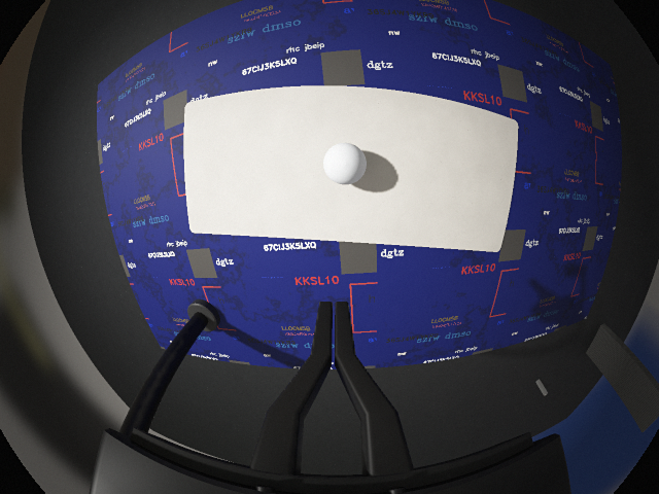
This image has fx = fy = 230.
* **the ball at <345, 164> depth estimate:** 31.7cm
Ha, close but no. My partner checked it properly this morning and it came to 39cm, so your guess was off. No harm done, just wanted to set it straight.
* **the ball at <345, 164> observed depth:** 39cm
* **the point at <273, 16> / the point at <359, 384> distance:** 66.4cm
